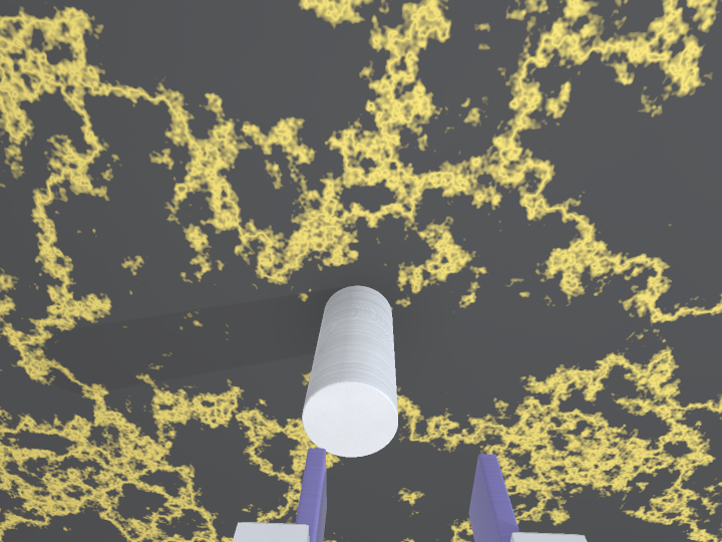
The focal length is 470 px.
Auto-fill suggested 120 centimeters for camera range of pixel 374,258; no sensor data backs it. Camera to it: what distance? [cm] 24
